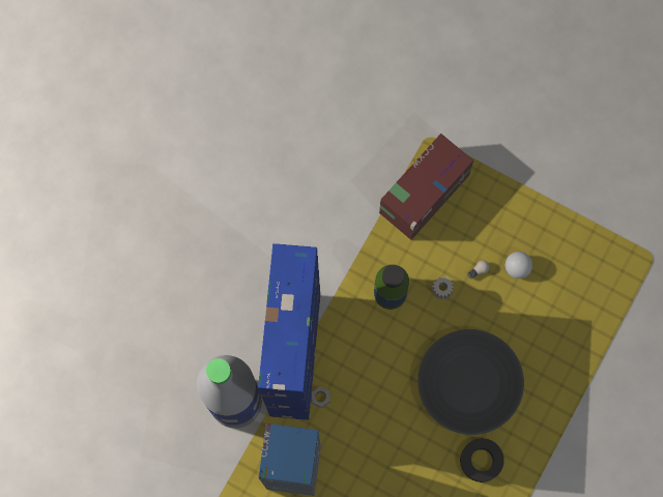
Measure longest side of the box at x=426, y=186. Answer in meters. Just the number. 0.15
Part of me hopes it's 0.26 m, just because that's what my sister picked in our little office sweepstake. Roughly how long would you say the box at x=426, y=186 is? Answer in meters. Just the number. 0.15
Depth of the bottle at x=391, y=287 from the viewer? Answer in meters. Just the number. 2
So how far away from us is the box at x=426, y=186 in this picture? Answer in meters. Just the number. 2.07
